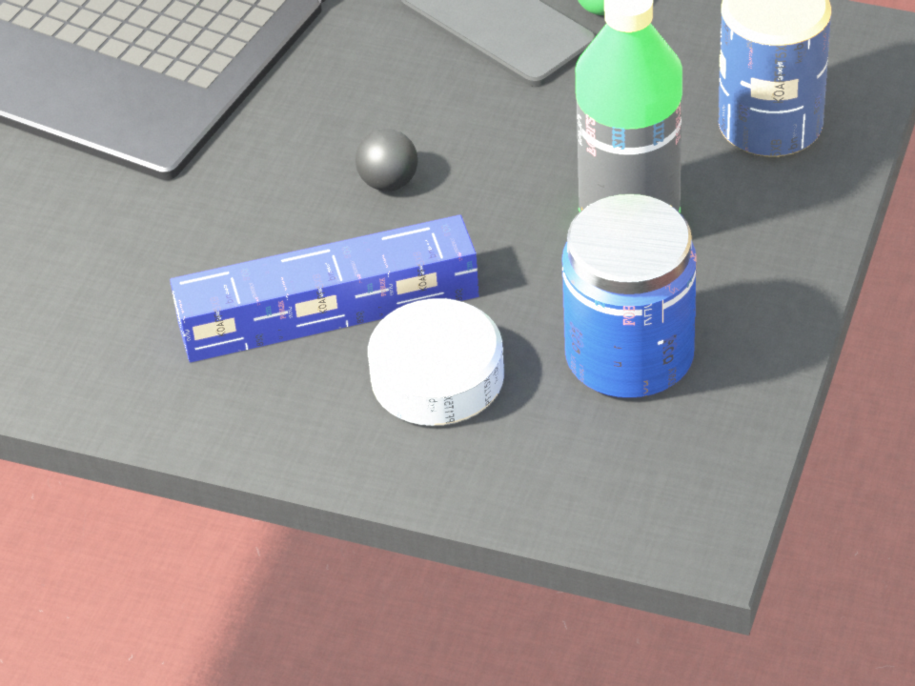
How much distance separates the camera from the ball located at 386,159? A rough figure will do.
about 172 centimeters

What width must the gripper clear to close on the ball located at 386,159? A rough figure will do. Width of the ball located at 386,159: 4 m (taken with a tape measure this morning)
That 4 m doesn't fit this picture. I'd estimate 4 centimeters.

